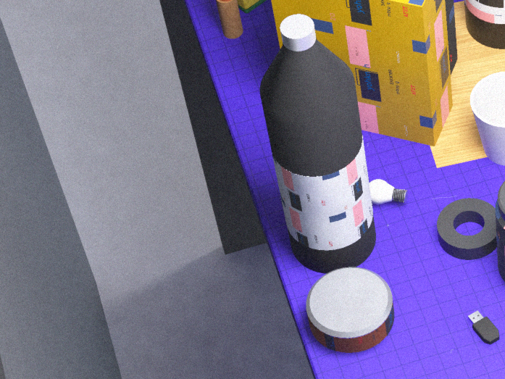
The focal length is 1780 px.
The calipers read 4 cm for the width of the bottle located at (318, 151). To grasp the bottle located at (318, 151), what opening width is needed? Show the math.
True size ≈ 4.0 cm (as stated)
There's nothing to calculate: the width is 4.0 cm.
